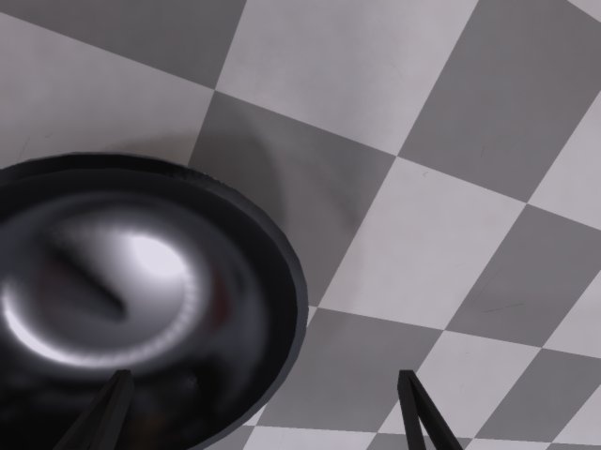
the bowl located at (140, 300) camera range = 14 centimetres
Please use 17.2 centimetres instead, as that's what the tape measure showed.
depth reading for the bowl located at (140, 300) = 17.2 centimetres
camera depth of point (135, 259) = 16.4 centimetres
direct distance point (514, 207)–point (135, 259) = 15 centimetres
